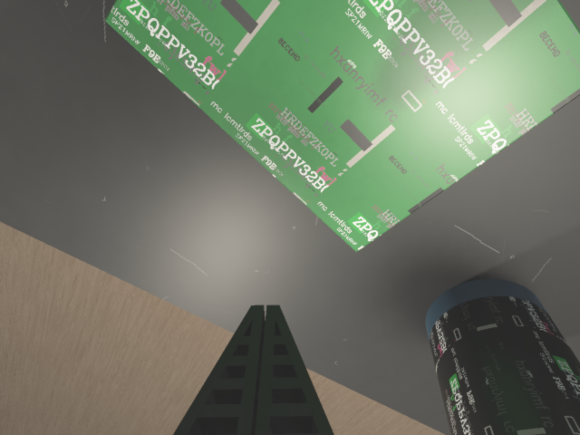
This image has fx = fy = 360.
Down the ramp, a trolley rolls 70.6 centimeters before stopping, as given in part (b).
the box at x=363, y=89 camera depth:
14.8 centimeters
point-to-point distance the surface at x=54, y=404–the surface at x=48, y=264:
108.9 centimeters
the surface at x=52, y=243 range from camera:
25 centimeters
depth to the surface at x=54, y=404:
201.1 centimeters
